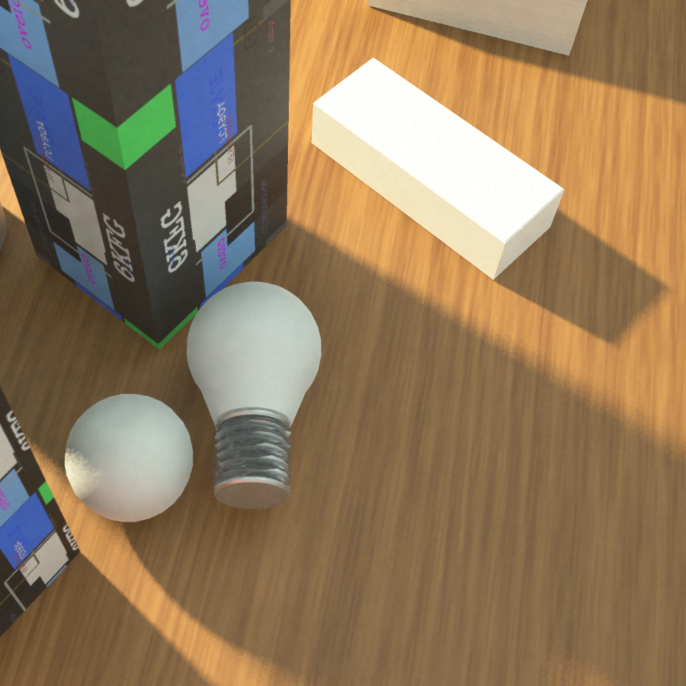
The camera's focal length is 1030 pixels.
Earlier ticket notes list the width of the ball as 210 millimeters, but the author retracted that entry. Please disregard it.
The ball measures 41 millimeters across.
